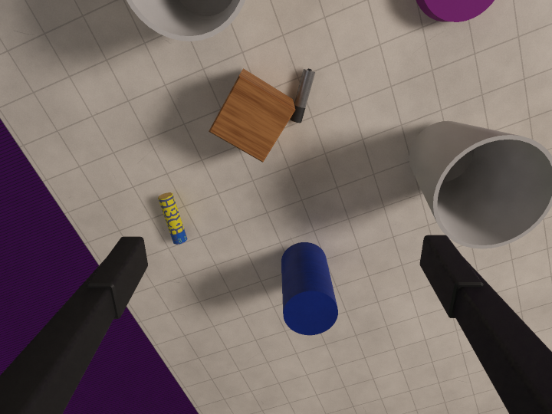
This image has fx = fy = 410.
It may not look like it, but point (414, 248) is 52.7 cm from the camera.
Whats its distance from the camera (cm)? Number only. 52.7
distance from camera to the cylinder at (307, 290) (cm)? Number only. 42.9
